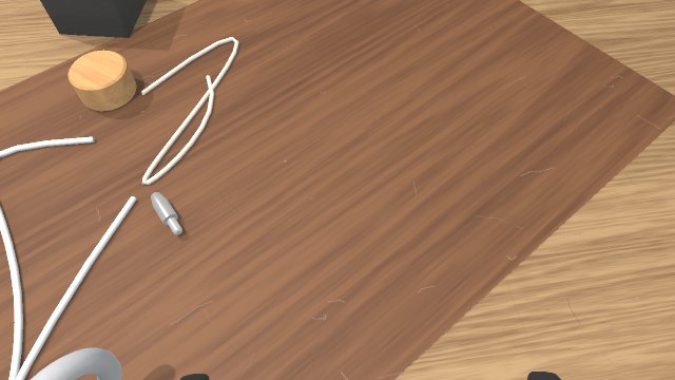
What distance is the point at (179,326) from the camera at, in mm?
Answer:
262
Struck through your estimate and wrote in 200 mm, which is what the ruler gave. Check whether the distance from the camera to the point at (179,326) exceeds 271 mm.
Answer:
No
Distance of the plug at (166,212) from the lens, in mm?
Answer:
221
